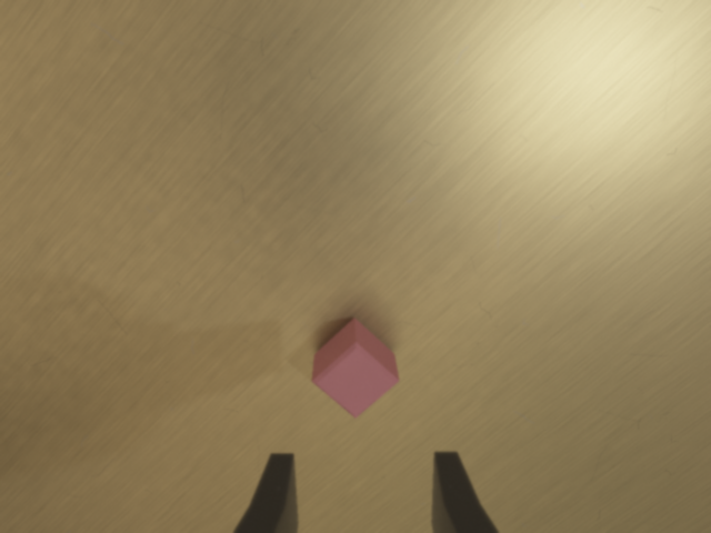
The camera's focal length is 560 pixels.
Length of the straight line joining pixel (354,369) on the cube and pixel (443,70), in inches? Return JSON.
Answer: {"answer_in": 4.3}
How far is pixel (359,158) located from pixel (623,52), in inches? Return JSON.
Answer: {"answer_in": 3.8}
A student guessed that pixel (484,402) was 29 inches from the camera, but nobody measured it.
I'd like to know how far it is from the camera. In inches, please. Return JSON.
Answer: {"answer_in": 9.2}
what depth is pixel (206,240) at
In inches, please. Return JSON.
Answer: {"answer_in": 8.2}
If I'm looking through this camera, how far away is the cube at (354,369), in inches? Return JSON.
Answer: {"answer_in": 7.9}
